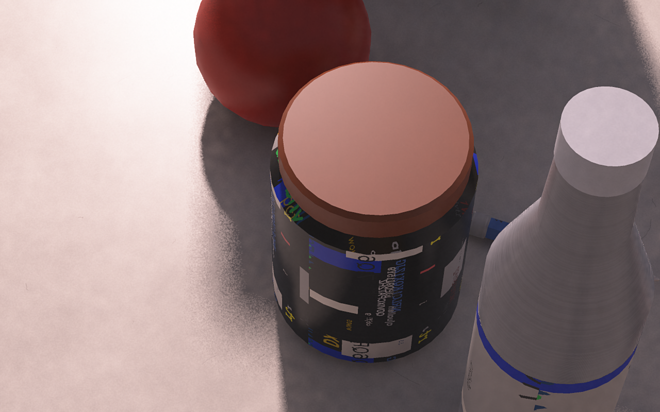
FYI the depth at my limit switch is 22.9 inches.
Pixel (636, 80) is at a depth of 32.3 inches.
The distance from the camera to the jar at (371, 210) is 25.2 inches.
